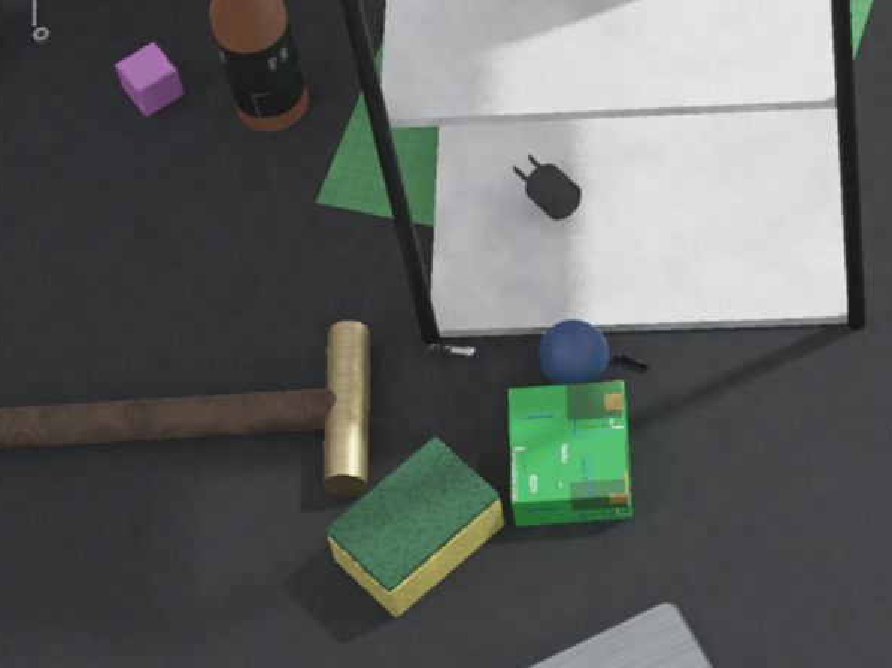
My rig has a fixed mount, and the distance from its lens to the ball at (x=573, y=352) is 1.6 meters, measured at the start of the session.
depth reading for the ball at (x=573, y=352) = 1.6 meters.
